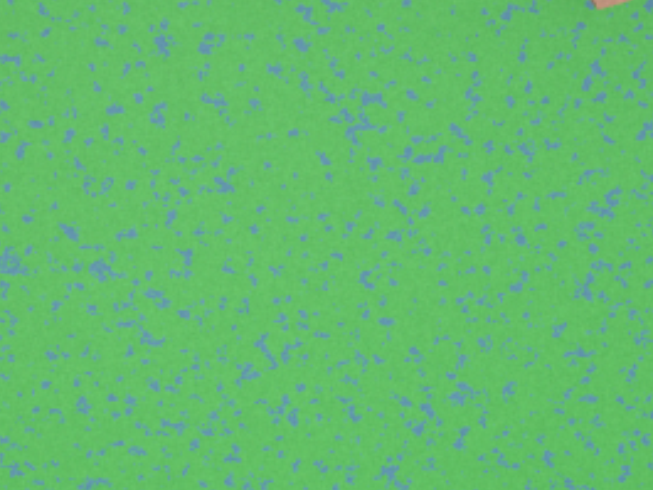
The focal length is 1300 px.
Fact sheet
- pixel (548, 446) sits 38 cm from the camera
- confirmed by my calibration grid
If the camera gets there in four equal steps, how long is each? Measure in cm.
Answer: 9.5 cm
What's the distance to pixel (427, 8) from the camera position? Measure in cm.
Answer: 32.8 cm
